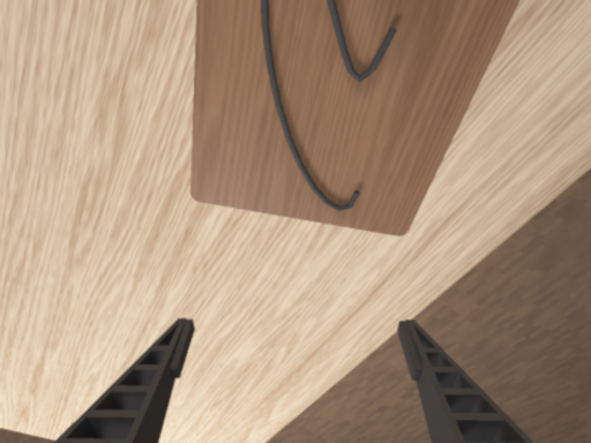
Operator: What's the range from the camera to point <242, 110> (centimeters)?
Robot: Roughly 29.7 centimeters.
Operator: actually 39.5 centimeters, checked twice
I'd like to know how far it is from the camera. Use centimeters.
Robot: The depth is 39.5 centimeters.
